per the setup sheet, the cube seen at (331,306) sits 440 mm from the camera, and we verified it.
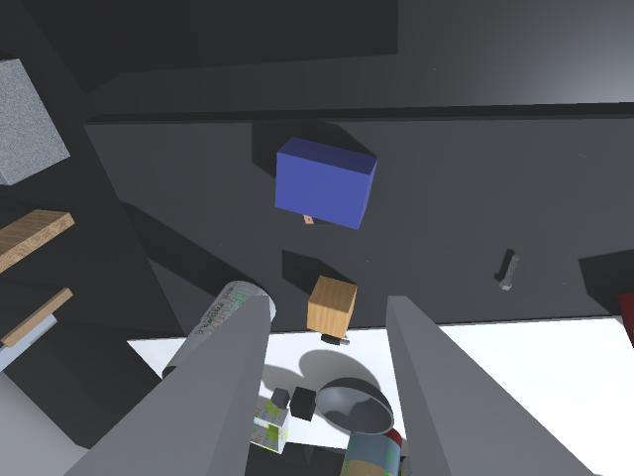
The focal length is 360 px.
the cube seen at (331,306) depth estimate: 440 mm
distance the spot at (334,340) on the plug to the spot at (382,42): 1263 mm
